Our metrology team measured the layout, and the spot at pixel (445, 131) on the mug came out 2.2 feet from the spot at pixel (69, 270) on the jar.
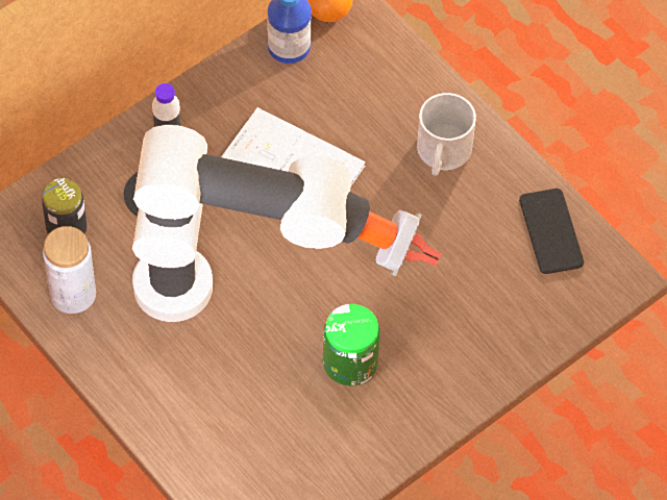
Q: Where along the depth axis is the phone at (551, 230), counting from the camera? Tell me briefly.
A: The depth is 12.9 feet.
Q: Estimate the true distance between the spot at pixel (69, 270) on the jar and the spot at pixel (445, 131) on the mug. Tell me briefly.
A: According to the information above, 2.2 feet.
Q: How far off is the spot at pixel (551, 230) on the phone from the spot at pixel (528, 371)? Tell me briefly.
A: It comes to 0.8 feet.
